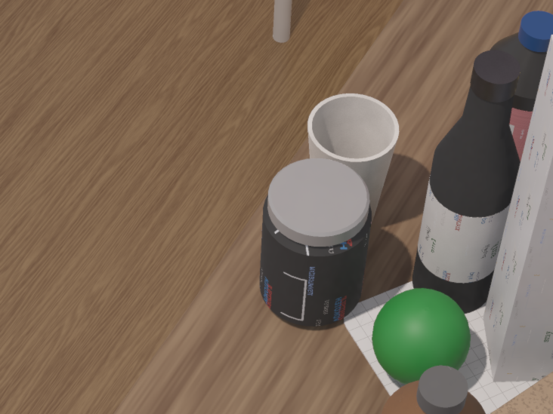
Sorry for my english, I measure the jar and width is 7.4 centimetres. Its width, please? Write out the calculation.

Real size = 7.4 cm (your figure)
There's nothing to calculate: the width is 7.4 cm.
